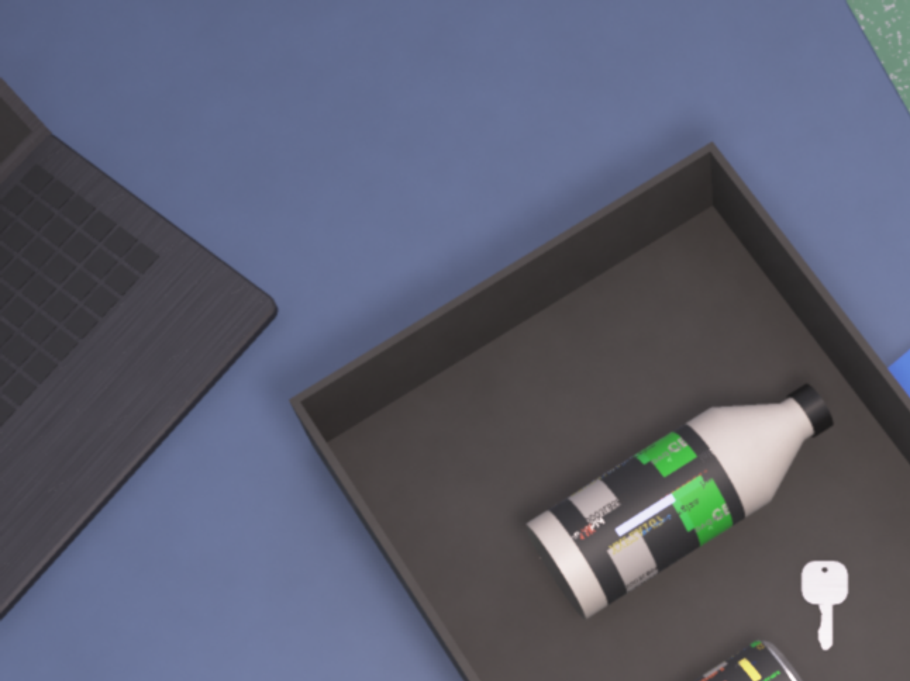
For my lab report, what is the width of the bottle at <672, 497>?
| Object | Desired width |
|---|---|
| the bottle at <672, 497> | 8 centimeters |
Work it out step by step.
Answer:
Distance ~ 131.4 cm
Edges: (658, 442), (717, 535)
Apparent size = sqrt((717 - 658)**2 + (535 - 442)**2) = 110 px
Focal length ~ 2260 px
Real size = distance * apparent size / focal length = 131.4 * 110 / 2260 = 6.4 cm
